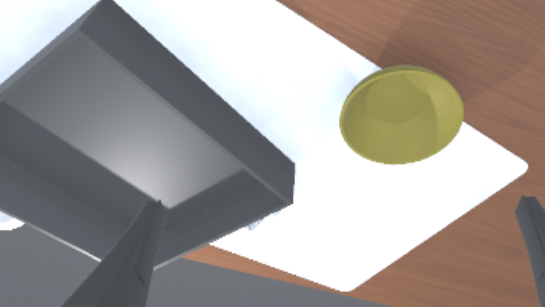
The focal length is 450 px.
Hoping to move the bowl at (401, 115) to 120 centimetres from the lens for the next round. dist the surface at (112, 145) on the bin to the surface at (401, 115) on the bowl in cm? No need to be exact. The vector from the surface at (112, 145) on the bin to the surface at (401, 115) on the bowl has a length of 31 centimetres.
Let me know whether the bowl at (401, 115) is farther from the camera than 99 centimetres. no
